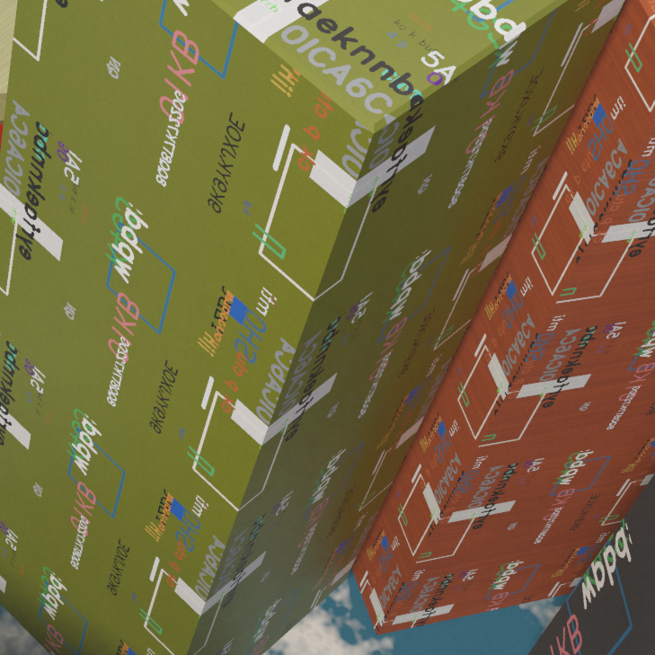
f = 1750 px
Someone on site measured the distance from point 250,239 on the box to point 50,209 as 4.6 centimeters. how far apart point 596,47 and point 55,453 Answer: 12.3 centimeters
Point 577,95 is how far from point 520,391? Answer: 6.4 centimeters
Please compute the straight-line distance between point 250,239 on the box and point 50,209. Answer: It comes to 4.6 centimeters.
